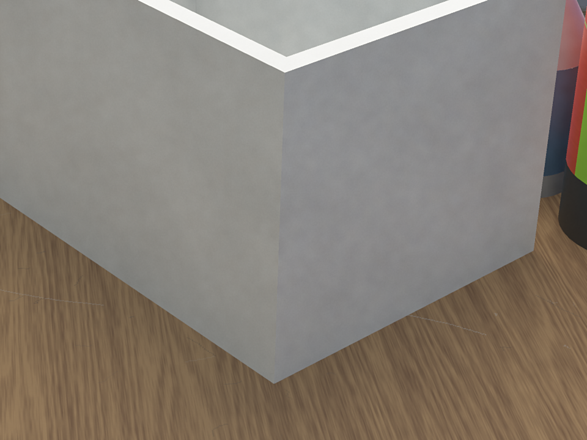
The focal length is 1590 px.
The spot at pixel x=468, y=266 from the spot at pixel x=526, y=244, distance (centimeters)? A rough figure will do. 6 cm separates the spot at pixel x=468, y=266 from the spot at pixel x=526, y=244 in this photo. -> 6 cm, going by the figure you gave.
